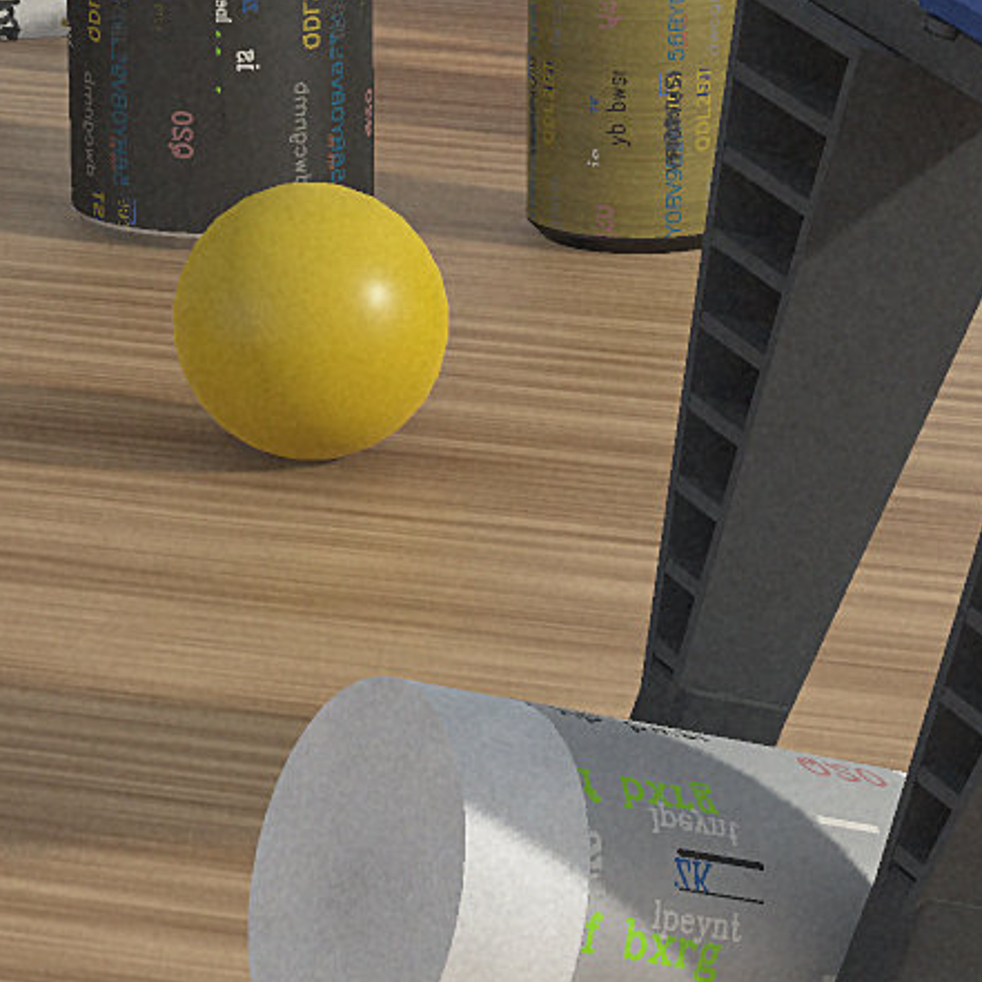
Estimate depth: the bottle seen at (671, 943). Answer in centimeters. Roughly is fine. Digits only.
55
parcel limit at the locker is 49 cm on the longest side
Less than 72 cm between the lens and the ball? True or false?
False
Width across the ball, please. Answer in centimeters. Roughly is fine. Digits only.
6
